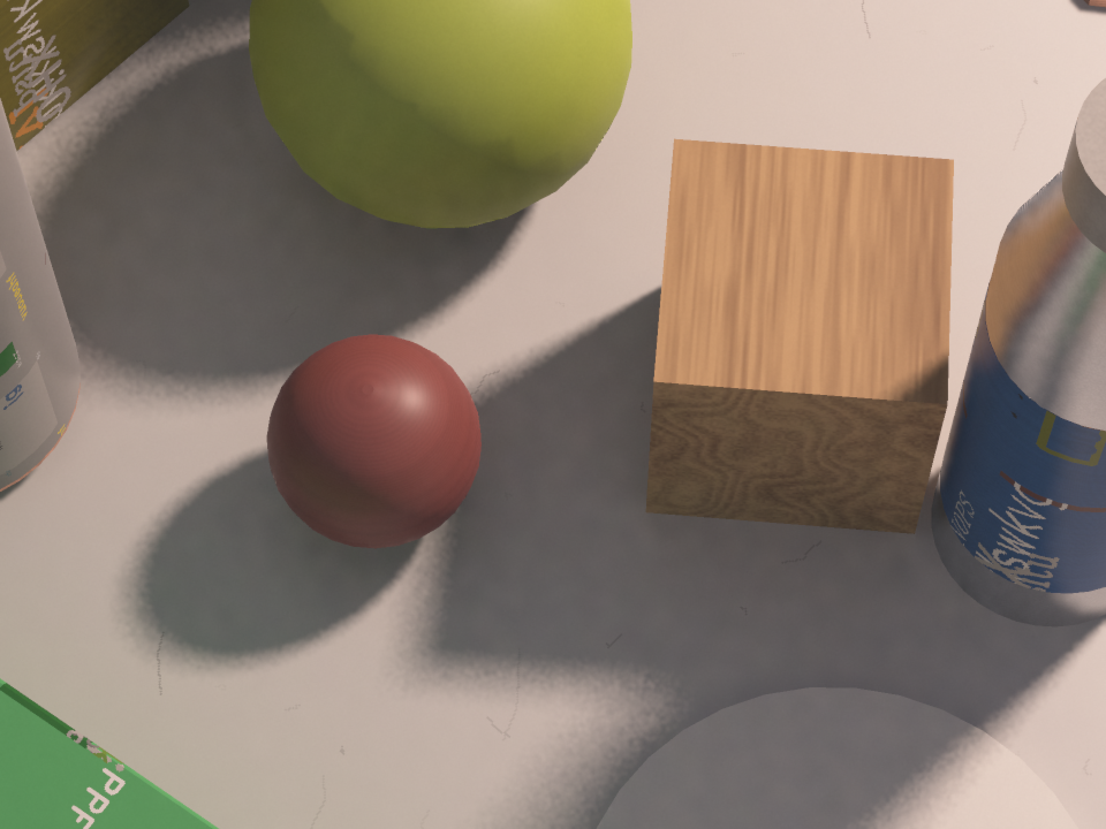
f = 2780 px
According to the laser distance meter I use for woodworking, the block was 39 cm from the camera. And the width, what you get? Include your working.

Depth = 39.0 cm (your figure)
Opposite edges: (657, 326), (948, 347)
Apparent size = √((948 − 657)² + (347 − 326)²) = 292 px
Actual size = depth × apparent size / focal length = 39.0 × 292 / 2780 = 4.1 cm
